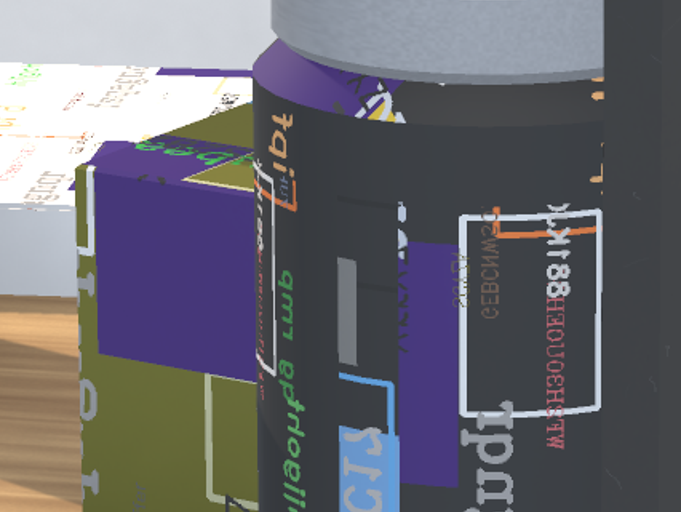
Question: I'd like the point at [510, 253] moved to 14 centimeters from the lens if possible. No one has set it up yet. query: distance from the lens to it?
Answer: 83.3 centimeters.

